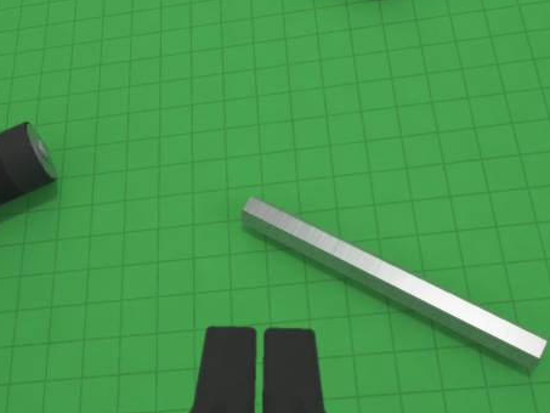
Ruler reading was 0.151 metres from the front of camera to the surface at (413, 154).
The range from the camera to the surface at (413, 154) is 0.151 metres.
